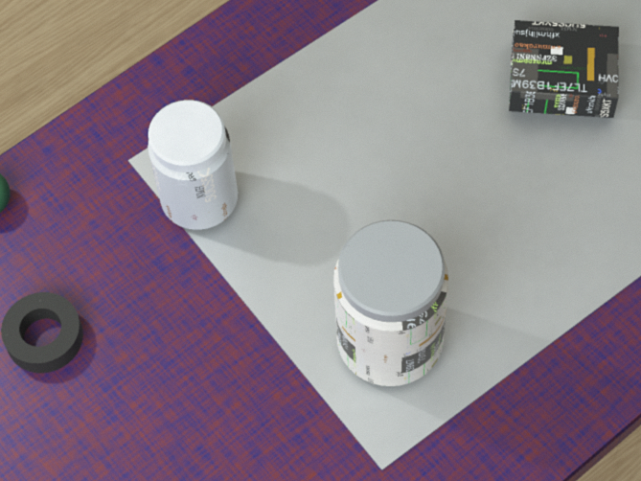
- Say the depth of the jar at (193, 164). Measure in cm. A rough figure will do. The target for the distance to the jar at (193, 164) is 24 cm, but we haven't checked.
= 122
